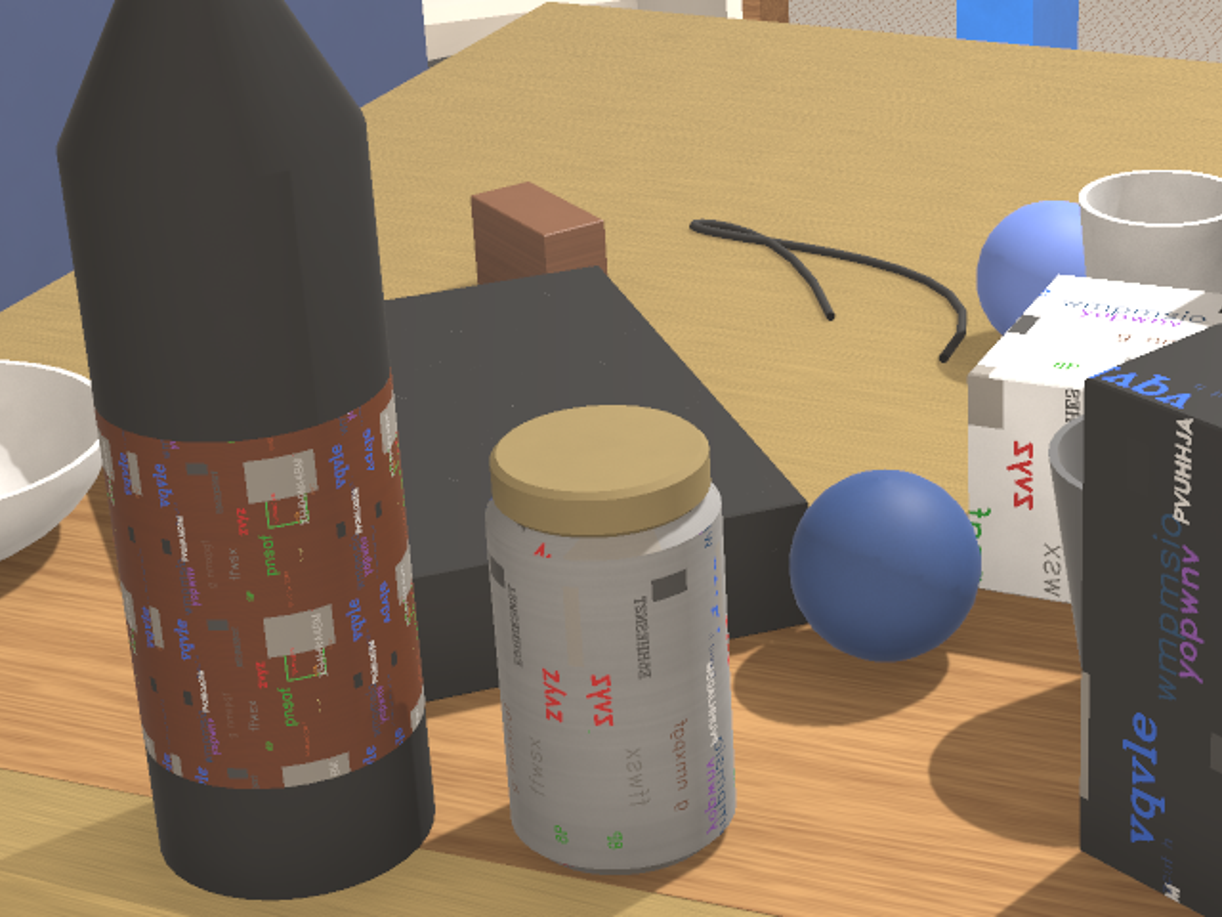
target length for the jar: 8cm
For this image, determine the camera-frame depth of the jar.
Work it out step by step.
True size ≈ 14.4 cm
Edges: (595, 405), (628, 874)
Size in the image = sqrt((628 - 595)^2 + (874 - 405)^2) = 470 px
Focal length ≈ 2870 px
Distance = focal length * true size / size in the image = 2870 * 14.4 / 470 = 87.9 cm
